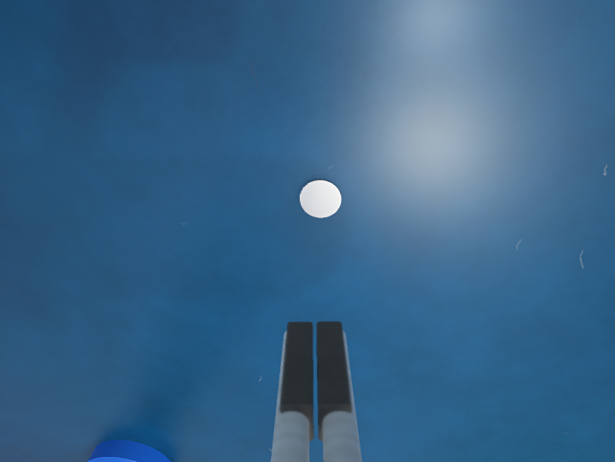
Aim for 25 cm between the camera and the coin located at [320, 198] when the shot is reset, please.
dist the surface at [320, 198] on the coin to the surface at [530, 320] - 17.5 cm
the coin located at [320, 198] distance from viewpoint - 20.9 cm
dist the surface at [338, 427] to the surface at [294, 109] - 15.4 cm
